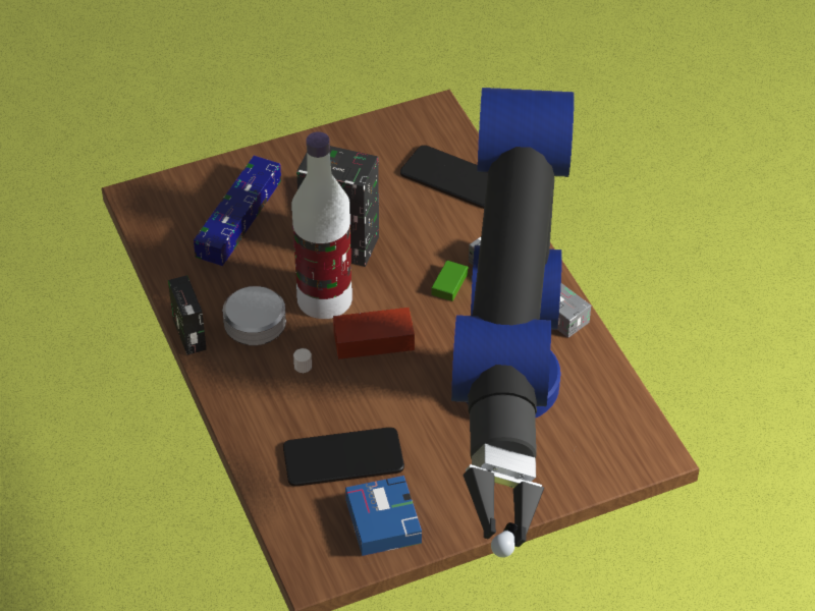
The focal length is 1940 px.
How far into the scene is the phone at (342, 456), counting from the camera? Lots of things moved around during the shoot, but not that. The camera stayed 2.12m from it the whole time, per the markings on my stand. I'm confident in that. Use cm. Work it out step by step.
Distance from the camera = 212.0 cm (as stated)
So the depth is 212.0 cm.
